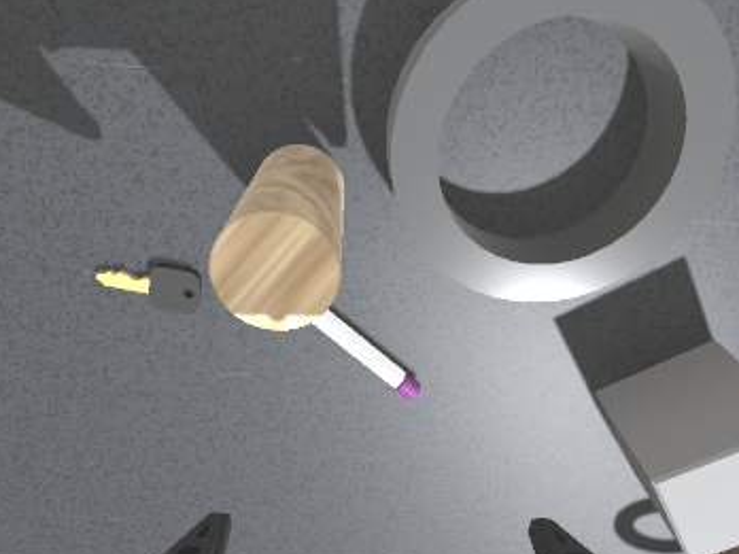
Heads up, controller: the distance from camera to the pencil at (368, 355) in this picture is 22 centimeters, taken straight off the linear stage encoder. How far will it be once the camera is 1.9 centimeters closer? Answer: 20.1 centimeters
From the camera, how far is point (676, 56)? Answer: About 15.9 centimeters
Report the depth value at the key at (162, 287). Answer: About 20.9 centimeters
